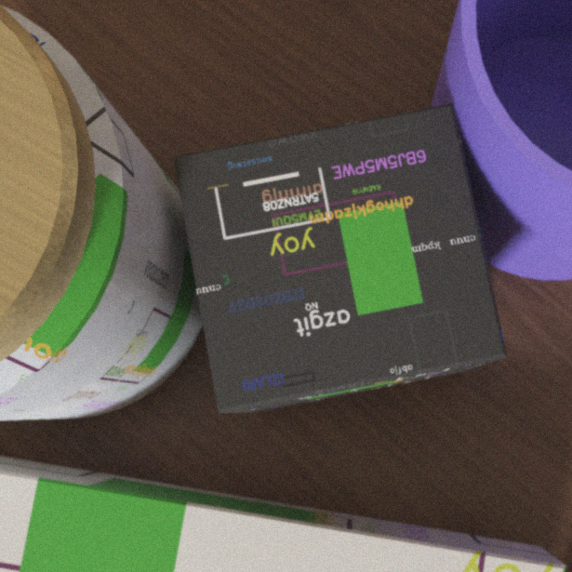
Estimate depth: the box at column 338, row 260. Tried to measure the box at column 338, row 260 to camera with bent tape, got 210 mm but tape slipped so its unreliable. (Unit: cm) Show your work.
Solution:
Actual size ≈ 6.5 cm
Opposite edges: (196, 287), (480, 233)
Apparent size = √((480 - 196)² + (287 - 233)²) = 289 px
Focal length ≈ 950 px
Depth = focal length × actual size / apparent size = 950 × 6.5 / 289 = 21.4 cm
